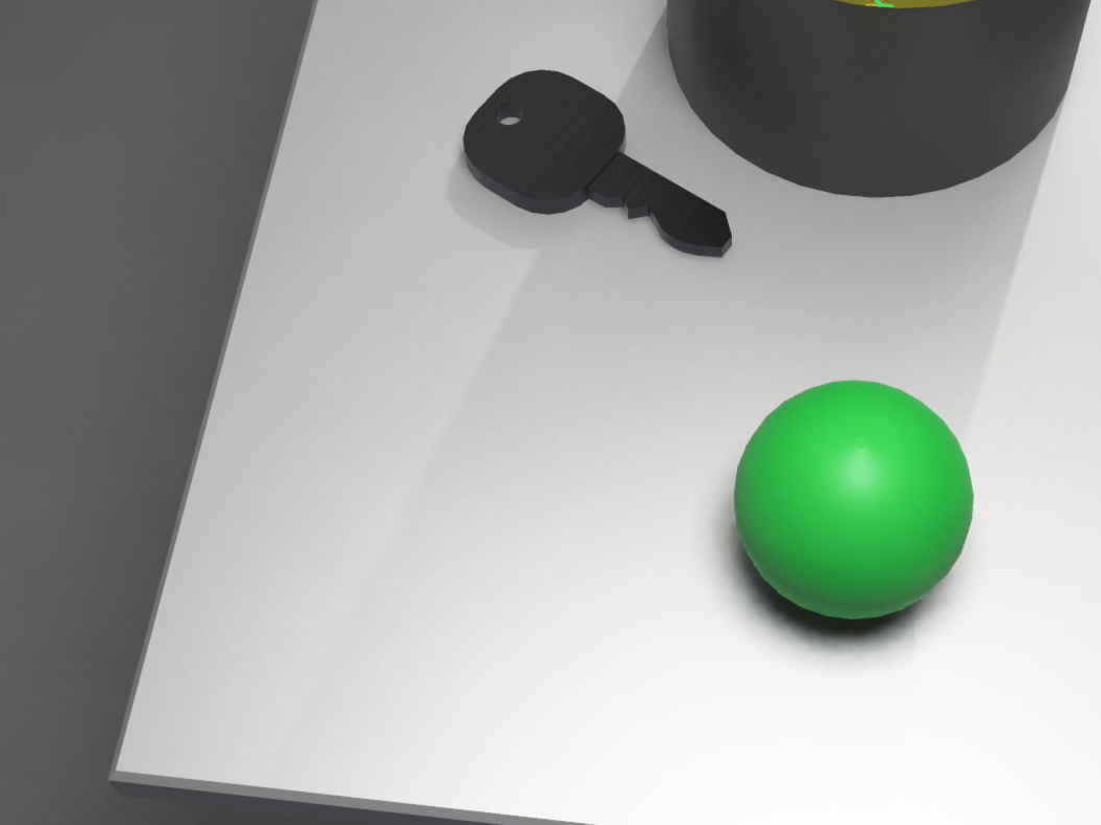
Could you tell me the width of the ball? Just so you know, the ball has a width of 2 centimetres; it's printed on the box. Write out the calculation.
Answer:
Real size = 2.0 cm, as given
No estimate is needed, so the answer is 2.0 cm.
